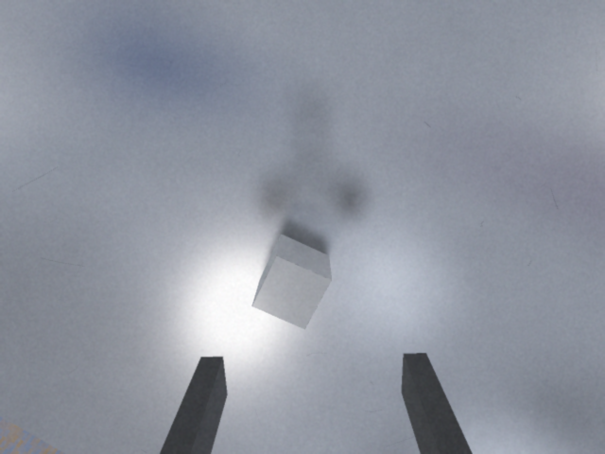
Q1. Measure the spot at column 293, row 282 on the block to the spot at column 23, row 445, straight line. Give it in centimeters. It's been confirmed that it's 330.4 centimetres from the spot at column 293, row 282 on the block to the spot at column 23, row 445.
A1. 330.4 cm

